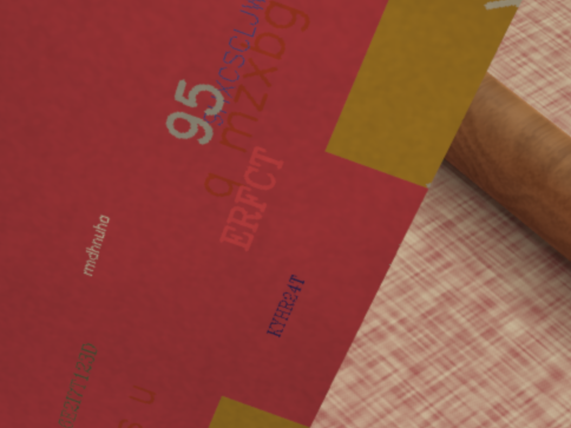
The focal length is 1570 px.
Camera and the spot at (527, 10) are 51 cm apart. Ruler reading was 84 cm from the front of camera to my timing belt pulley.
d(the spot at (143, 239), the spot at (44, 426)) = 3 cm
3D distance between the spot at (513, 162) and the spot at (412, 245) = 3 cm
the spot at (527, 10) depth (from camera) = 51 cm
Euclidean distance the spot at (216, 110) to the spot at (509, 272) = 29 cm
